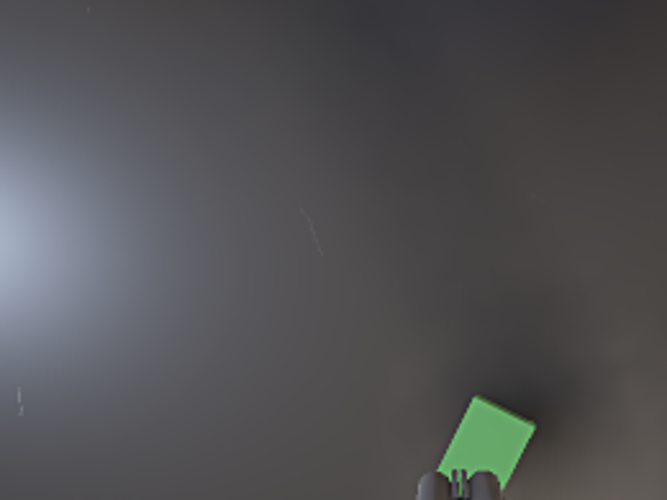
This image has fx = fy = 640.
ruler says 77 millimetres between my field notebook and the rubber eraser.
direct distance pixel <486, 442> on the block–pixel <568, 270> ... 65 millimetres
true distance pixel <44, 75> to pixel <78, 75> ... 24 millimetres
